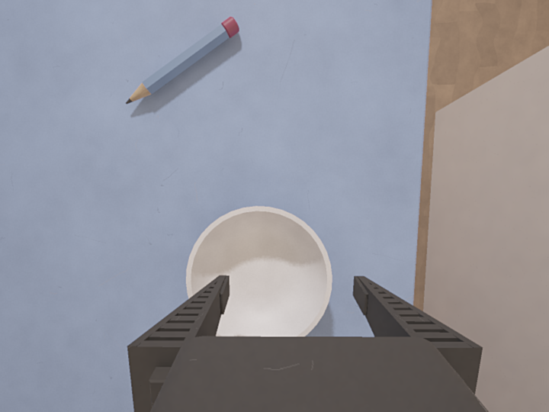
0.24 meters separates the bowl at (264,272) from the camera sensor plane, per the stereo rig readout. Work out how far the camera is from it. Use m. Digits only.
0.24
